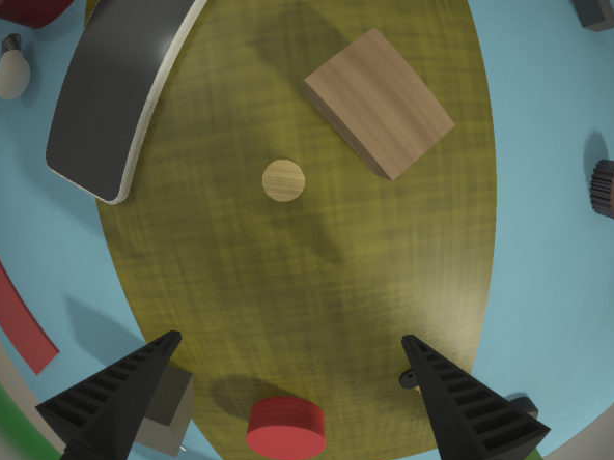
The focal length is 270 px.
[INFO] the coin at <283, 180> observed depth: 12 cm
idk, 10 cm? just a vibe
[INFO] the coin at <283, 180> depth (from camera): 12 cm
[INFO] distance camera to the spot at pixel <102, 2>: 8 cm
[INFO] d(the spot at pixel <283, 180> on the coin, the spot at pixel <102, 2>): 15 cm
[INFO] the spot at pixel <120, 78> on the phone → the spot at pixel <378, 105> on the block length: 12 cm
